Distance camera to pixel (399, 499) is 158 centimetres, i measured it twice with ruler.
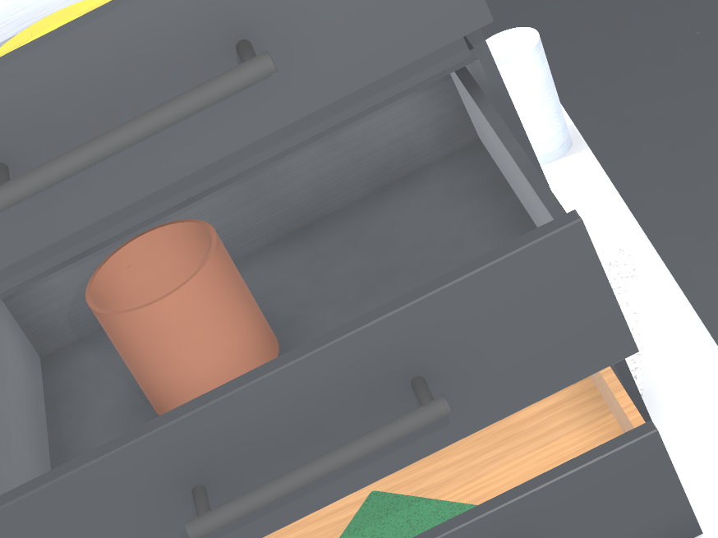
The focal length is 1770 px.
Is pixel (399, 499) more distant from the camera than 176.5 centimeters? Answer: no
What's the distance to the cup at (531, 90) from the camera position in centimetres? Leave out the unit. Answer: 197.6
